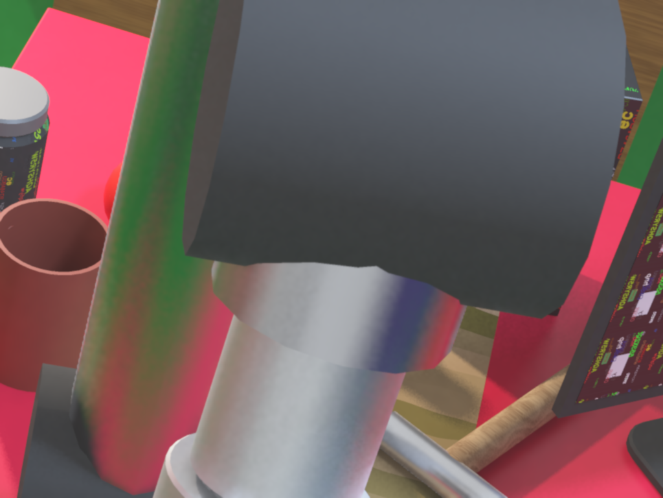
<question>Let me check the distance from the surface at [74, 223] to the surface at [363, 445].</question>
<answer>Around 29.6 inches, point to point.</answer>
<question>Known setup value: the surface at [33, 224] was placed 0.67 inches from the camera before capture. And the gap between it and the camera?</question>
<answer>0.67 inches can't be right. It looks like about 56 inches.</answer>
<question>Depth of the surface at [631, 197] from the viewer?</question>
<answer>69.6 inches, roughly.</answer>
